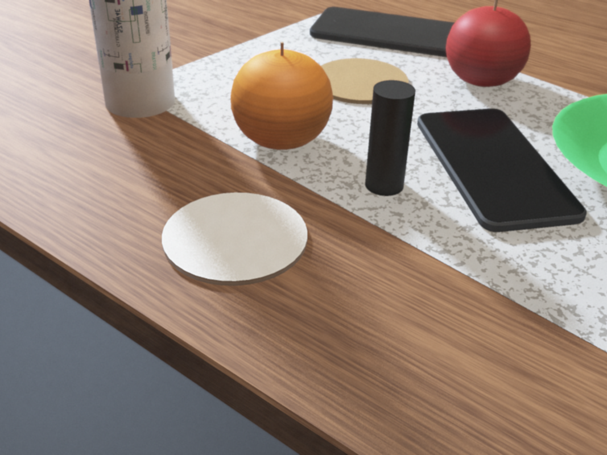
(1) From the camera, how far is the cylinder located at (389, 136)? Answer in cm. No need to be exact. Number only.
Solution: 50
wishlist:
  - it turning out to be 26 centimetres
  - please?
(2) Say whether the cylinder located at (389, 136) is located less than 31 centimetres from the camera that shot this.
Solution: no
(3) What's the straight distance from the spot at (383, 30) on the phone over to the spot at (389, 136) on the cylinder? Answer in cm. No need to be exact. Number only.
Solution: 29
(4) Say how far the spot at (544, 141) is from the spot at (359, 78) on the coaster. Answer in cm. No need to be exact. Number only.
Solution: 18
